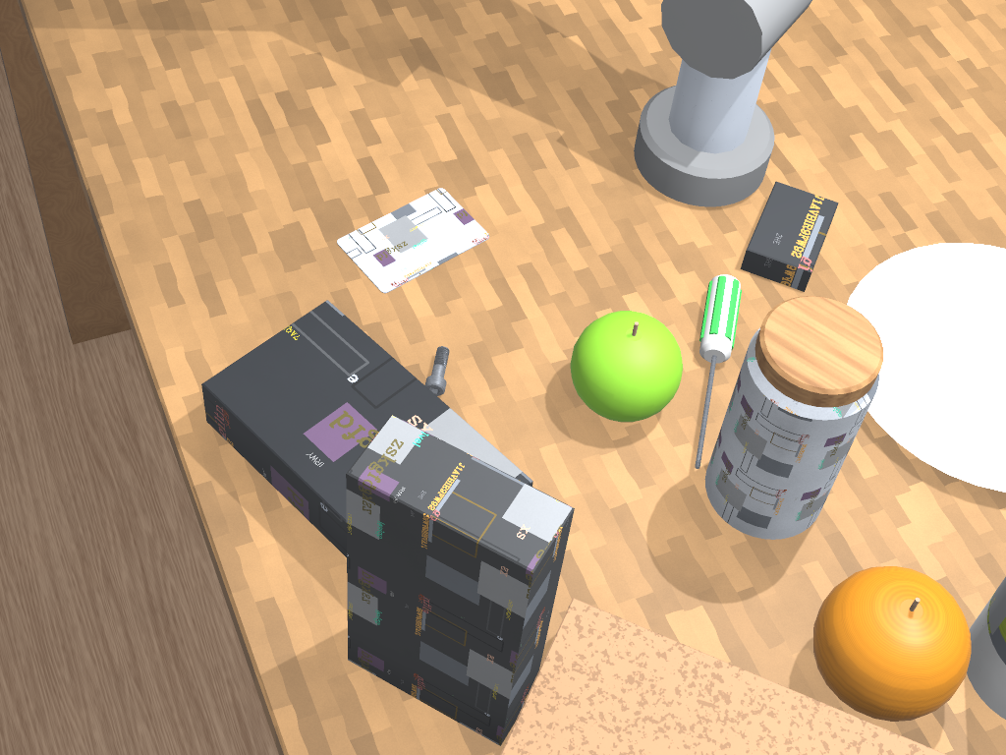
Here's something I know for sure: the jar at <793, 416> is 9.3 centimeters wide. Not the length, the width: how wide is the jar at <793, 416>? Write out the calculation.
True span = 9.3 cm (from the question)
There's nothing to calculate: the width is 9.3 cm.
